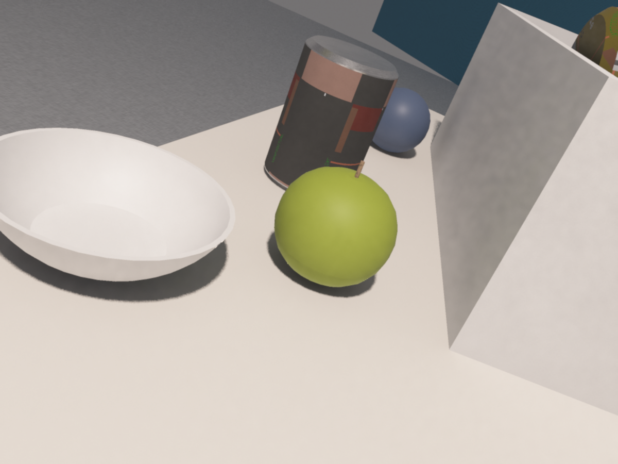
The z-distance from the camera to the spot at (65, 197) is 34 centimeters.
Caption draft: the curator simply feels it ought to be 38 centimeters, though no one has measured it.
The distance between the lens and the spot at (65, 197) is 34 centimeters.
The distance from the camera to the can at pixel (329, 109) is 43 centimeters.
